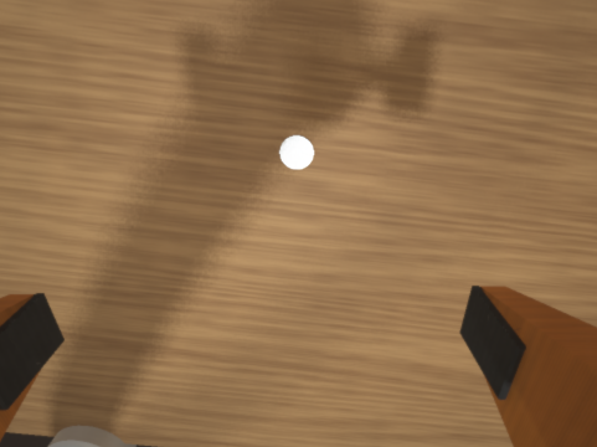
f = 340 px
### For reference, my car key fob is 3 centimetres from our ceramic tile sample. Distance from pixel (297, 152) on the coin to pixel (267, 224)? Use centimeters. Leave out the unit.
6.4

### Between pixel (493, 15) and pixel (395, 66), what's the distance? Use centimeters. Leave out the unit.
6.3

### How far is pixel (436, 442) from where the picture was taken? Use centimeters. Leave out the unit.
37.8

